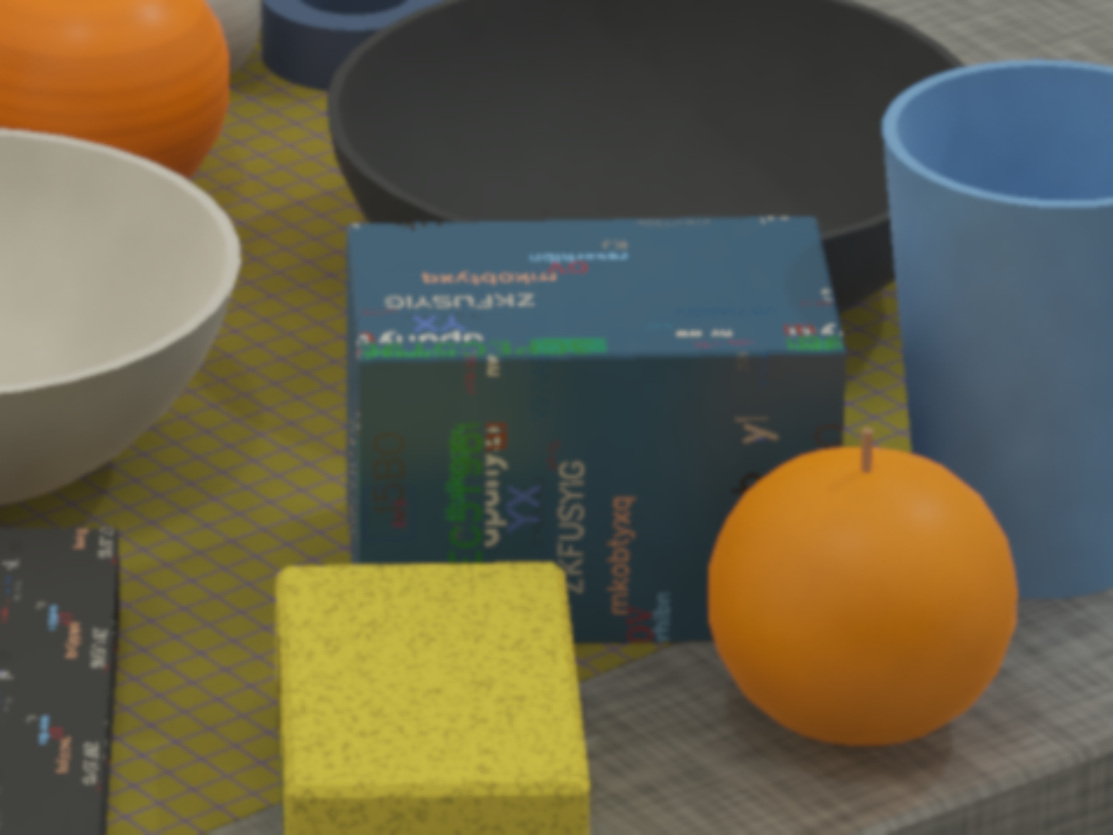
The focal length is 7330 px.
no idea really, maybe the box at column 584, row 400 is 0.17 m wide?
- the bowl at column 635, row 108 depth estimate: 1.93 m
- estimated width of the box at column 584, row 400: 0.11 m
